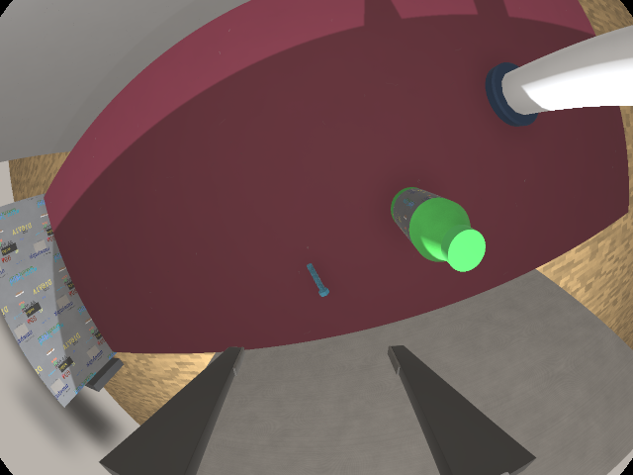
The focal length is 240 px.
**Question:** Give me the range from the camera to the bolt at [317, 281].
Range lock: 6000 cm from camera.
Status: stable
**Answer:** It looks closer to 31.1 cm, so I'd double-check that 6000 cm.

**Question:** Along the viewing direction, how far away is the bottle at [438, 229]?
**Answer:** Roughly 15.9 cm from the viewpoint.

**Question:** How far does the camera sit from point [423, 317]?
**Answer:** Depth: 77.9 cm.

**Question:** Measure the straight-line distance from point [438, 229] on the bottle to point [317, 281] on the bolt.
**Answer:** I get 18.7 cm.

